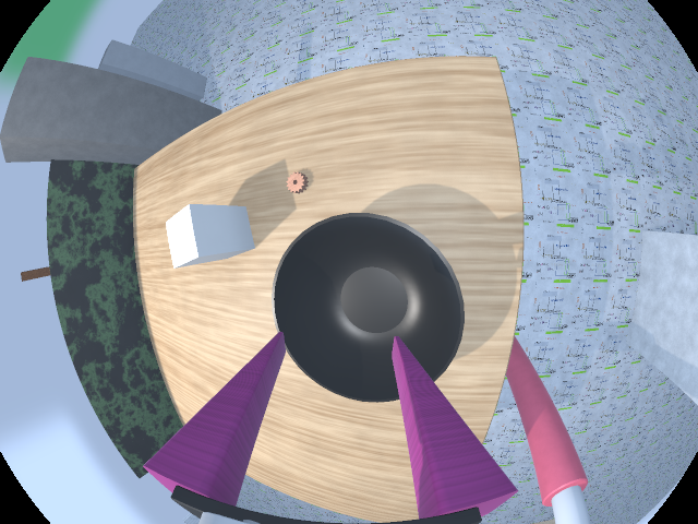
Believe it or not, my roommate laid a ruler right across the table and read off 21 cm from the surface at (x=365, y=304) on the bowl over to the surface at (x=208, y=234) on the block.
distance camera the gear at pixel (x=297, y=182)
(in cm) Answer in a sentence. The depth is 29.4 cm.
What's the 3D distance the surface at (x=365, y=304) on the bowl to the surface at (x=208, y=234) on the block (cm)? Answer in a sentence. I'll go with the given 21 cm.
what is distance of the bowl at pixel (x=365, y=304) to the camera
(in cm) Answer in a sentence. The depth is 29.1 cm.
